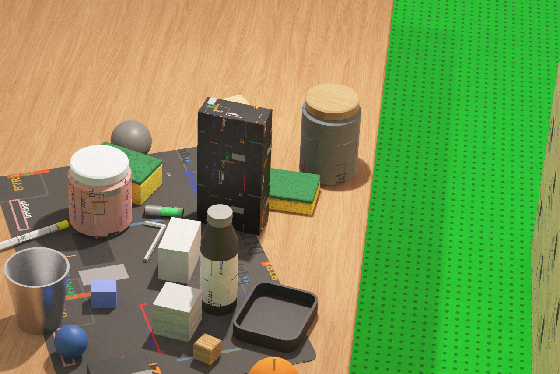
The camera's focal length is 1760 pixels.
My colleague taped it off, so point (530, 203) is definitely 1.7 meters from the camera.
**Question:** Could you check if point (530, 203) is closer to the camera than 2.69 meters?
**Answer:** yes

